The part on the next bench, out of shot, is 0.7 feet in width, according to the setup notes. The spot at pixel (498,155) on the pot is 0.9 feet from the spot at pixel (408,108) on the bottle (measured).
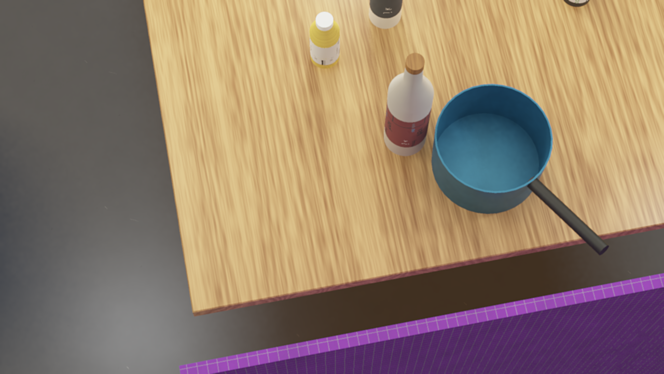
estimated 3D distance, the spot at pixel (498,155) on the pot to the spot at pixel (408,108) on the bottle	0.9 feet
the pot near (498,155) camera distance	7.7 feet
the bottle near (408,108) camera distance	7 feet
